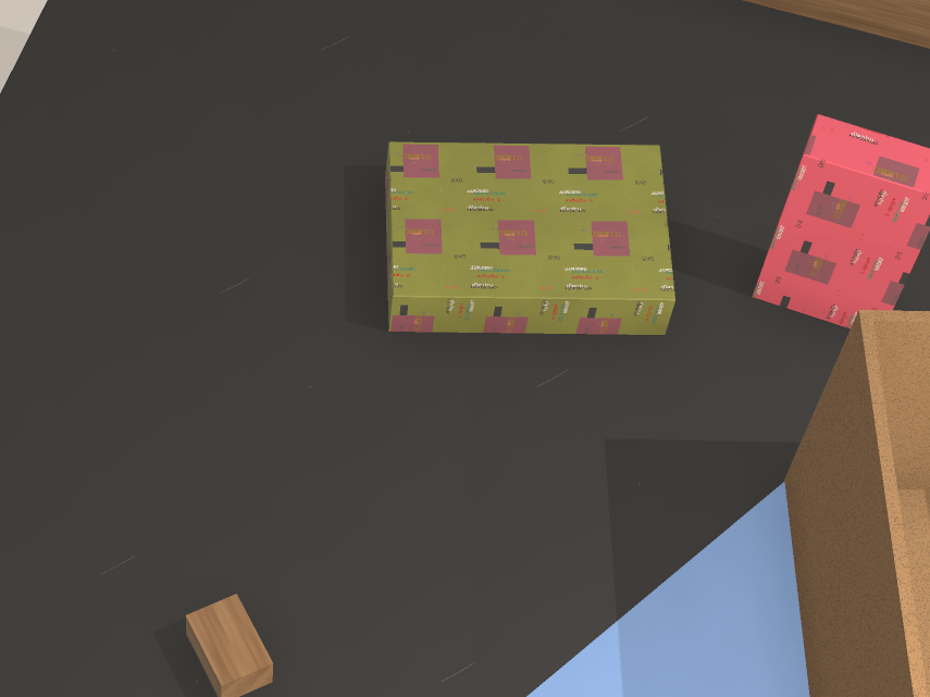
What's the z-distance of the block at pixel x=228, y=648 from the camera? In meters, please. 1.49 m
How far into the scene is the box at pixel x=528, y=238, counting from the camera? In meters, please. 1.64 m
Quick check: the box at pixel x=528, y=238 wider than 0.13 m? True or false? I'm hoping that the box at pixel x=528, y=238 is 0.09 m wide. True
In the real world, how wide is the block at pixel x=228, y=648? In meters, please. 0.04 m
